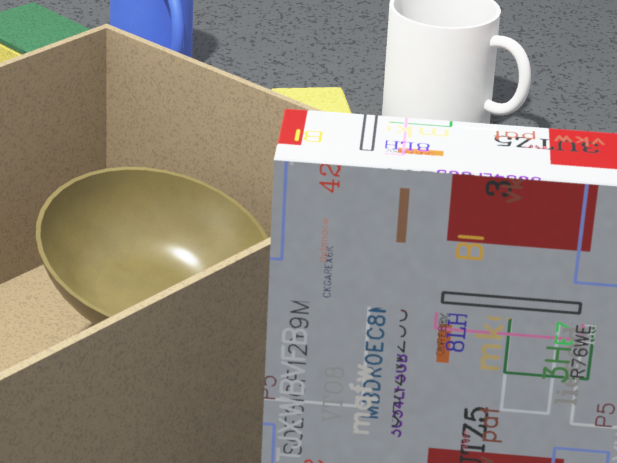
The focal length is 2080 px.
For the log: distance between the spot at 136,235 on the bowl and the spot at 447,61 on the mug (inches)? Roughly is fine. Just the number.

16

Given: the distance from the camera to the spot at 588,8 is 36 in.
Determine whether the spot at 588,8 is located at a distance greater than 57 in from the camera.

No

